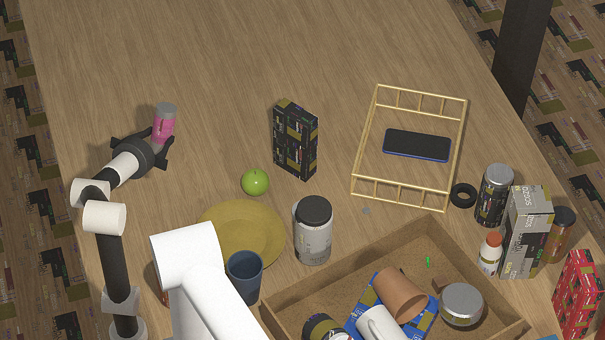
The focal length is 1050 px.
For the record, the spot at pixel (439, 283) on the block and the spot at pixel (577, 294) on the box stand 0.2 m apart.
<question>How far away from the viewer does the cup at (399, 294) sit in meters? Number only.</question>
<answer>1.43</answer>
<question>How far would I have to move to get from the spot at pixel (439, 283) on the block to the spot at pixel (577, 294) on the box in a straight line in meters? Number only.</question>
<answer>0.2</answer>
